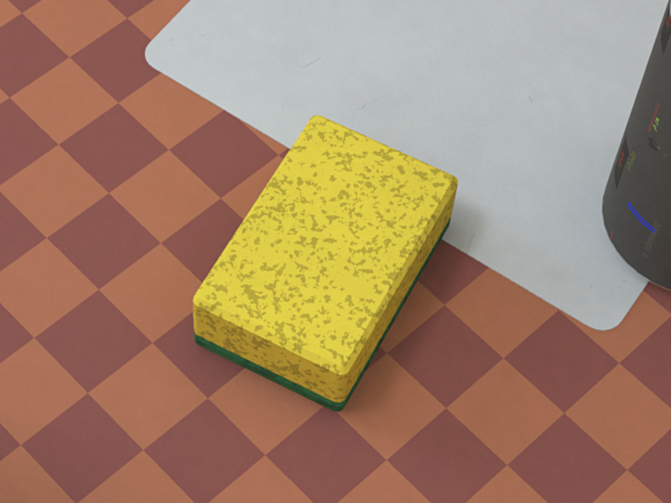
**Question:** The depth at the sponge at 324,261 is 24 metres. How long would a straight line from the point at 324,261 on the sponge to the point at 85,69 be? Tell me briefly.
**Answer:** Straight line: 0.138 metres.

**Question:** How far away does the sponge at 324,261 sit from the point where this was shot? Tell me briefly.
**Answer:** That 24 metres doesn't fit this picture. I'd estimate 0.583 metres.

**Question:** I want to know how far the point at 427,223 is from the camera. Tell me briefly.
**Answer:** 0.594 metres or so.

